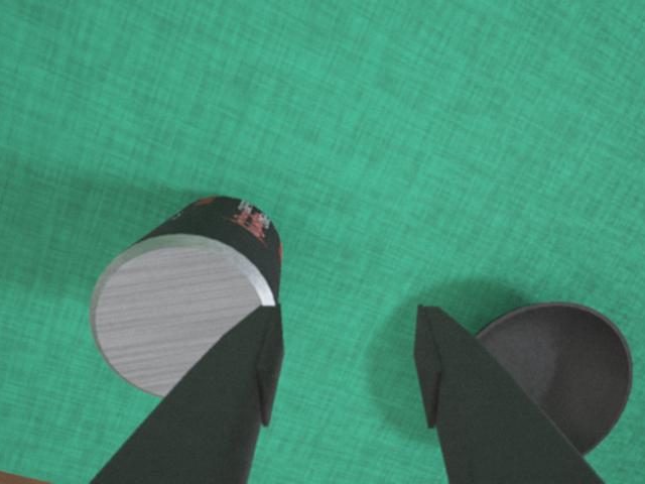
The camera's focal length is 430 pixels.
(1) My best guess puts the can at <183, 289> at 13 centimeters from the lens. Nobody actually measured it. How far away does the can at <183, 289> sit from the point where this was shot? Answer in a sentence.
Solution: The camera is separated from the can at <183, 289> by 17.1 centimeters.
